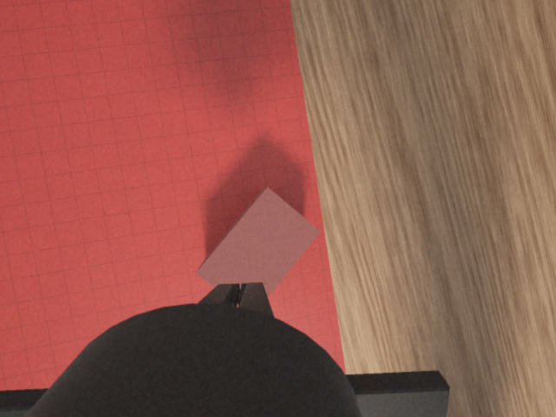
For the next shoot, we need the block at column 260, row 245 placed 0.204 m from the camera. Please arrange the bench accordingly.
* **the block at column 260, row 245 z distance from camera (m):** 0.196
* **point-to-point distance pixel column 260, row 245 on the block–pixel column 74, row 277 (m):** 0.15
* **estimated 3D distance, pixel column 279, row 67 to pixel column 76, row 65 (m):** 0.152
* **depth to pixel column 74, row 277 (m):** 0.233
